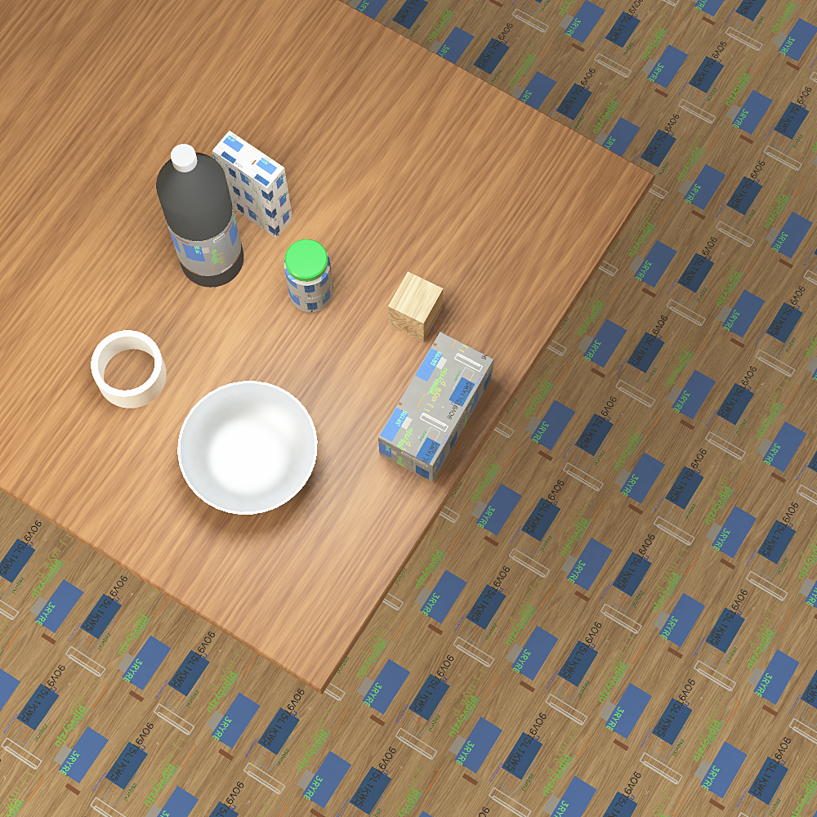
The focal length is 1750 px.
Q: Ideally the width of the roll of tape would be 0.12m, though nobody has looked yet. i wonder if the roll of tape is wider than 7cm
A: Yes
